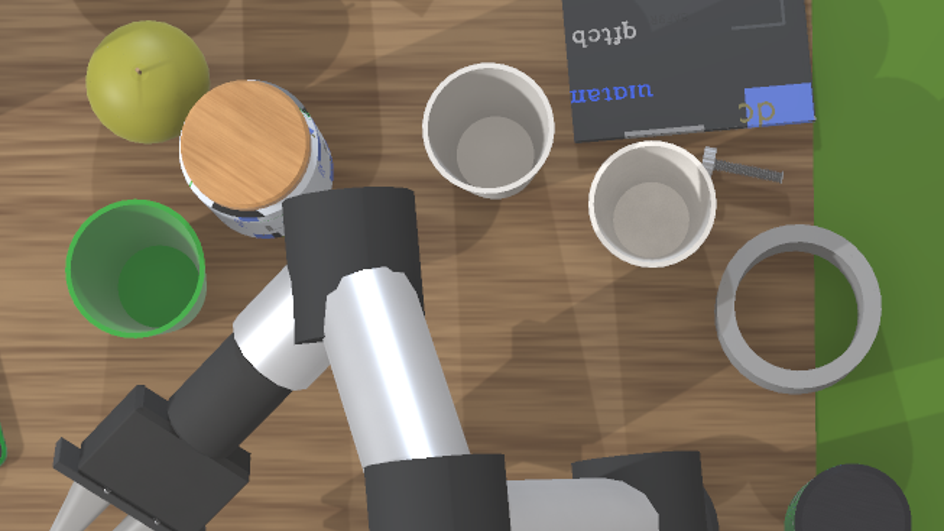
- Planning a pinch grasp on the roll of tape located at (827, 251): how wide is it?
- Roughly 0.09 m.
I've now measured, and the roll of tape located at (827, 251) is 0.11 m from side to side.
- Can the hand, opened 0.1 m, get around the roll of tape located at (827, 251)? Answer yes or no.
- No.
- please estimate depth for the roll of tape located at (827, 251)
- Roughly 2.24 m.
